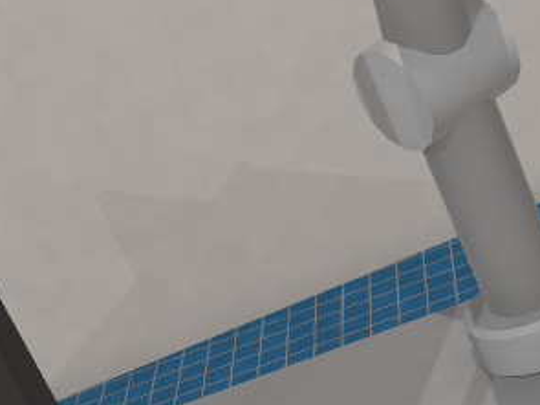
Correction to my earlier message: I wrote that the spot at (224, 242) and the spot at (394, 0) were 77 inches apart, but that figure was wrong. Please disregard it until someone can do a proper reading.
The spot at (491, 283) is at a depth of 43 inches.
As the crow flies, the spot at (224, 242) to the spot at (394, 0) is 82.3 inches.
